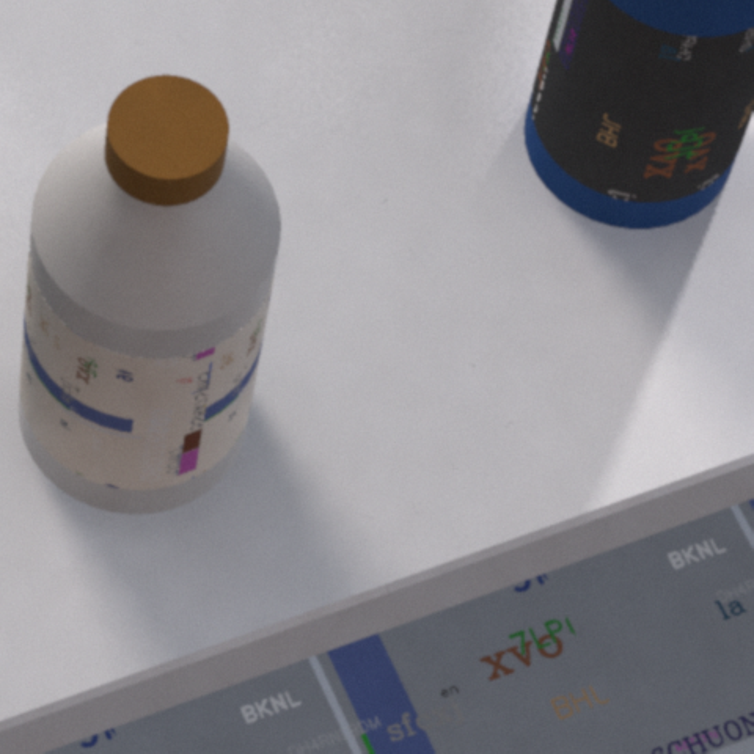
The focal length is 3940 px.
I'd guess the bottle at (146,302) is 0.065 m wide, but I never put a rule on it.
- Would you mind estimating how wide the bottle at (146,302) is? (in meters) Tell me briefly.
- For the bottle at (146,302), the width is 0.062 m.
